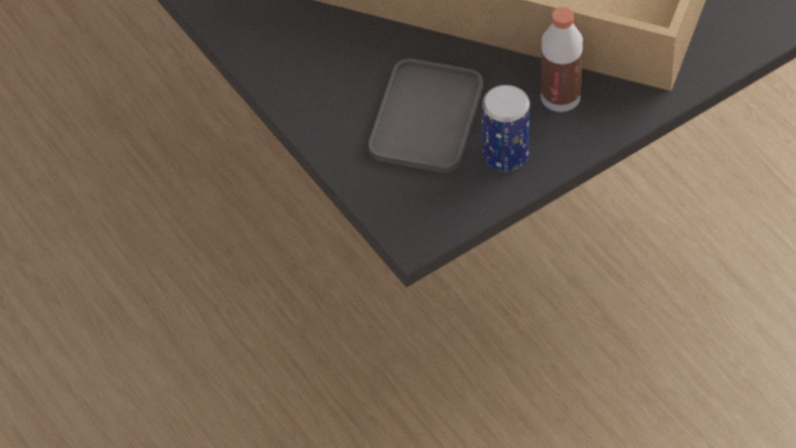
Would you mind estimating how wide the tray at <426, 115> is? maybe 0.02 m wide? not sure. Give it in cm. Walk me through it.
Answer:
Depth: about 376.9 cm
Edges: (383, 102), (470, 129)
Span in the image = sqrt((470 - 383)^2 + (129 - 102)^2) = 91 px
Focal length: about 2580 px
Physical span = depth * span in the image / focal length = 376.9 * 91 / 2580 = 13.3 cm
